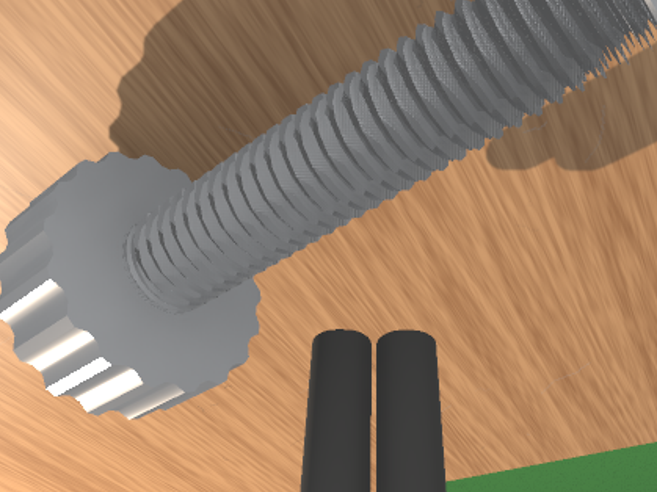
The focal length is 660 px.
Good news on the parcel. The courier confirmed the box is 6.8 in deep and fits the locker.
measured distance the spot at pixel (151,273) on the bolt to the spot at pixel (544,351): 4.5 in
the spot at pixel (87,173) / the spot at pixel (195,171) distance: 1 in
